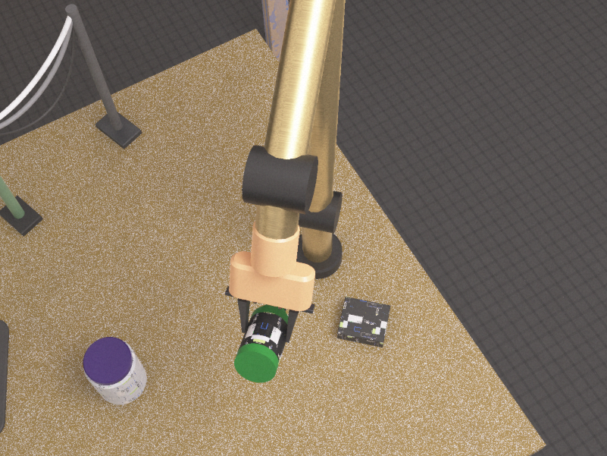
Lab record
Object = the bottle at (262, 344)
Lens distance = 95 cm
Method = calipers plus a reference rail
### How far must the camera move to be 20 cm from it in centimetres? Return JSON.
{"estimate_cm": 75}

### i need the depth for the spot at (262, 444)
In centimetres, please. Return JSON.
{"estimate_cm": 123}

